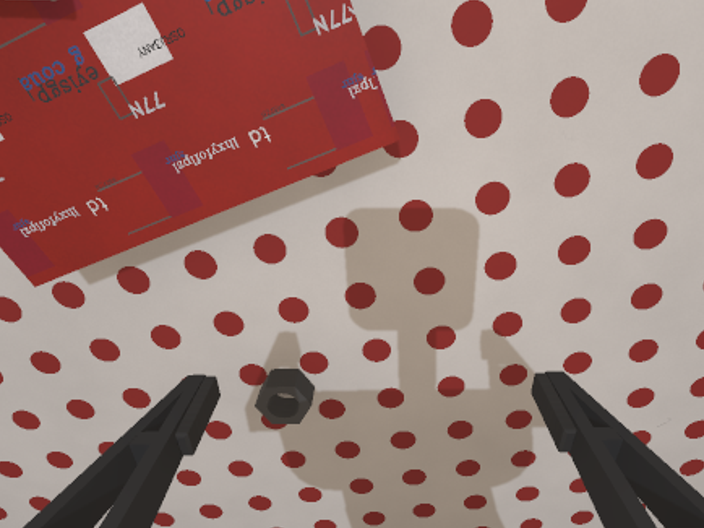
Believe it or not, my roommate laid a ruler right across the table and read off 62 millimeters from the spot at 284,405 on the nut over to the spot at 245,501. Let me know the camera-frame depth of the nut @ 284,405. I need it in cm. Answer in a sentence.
That's 14.6 cm.

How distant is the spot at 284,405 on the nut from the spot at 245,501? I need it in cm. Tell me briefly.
6.2 cm, as you mentioned.

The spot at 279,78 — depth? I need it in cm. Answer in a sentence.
That's 8.5 cm.

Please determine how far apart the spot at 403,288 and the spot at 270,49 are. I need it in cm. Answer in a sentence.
I get 7.5 cm.

